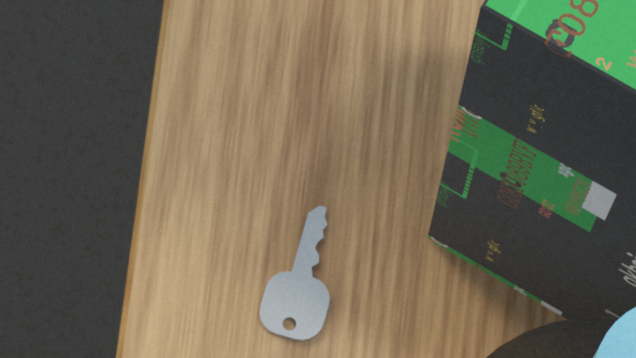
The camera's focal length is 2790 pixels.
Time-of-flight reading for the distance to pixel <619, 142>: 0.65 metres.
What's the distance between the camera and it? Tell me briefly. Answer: Using the given value, 0.65 metres.
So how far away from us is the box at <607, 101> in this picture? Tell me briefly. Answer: The depth is 0.63 metres.
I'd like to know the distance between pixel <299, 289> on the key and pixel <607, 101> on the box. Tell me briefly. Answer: Straight line: 0.2 metres.
